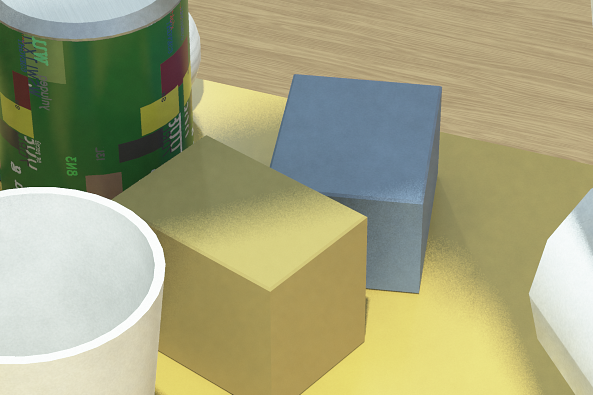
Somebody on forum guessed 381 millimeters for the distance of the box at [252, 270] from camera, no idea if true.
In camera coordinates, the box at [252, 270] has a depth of 701 millimeters.
